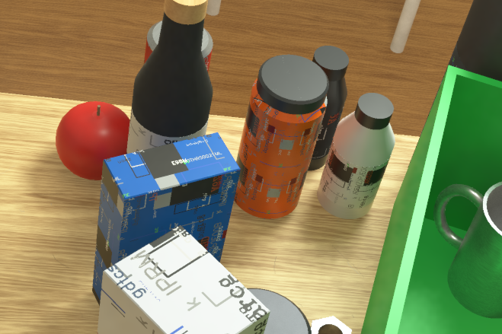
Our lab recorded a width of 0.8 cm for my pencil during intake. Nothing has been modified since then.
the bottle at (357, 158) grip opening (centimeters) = 4.9
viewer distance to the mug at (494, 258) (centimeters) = 88.8
